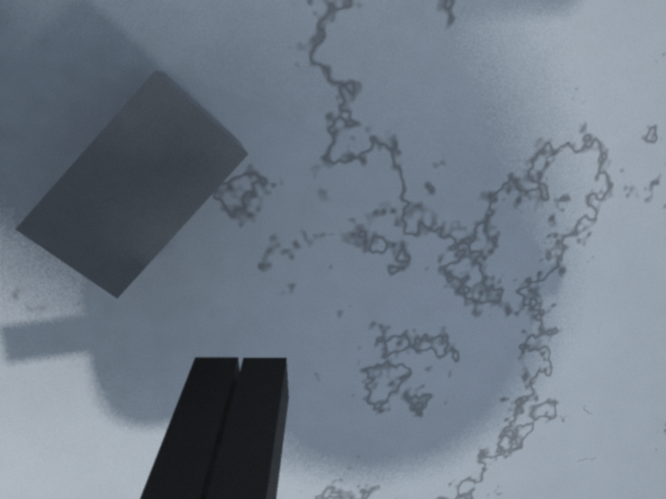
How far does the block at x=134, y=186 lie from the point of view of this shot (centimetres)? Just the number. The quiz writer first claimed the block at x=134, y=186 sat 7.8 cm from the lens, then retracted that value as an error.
10.6

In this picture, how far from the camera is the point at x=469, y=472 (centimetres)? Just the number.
18.9

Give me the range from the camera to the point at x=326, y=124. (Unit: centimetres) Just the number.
13.9

